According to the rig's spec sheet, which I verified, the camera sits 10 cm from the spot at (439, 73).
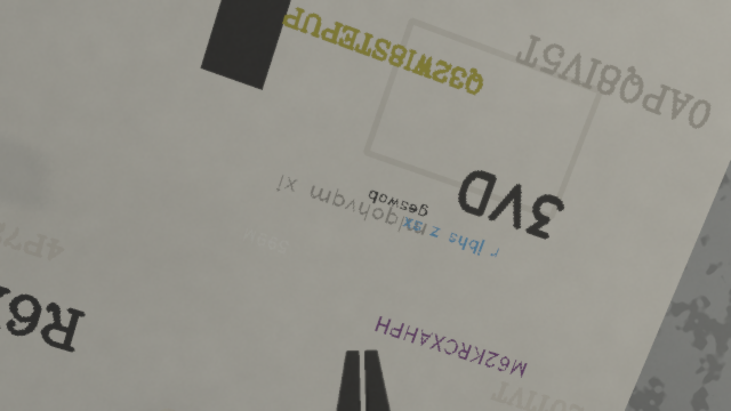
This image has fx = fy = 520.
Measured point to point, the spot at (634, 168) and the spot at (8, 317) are 12.8 cm apart.
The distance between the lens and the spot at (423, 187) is 10.3 cm.
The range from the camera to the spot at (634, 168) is 10.4 cm.
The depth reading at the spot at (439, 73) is 10 cm.
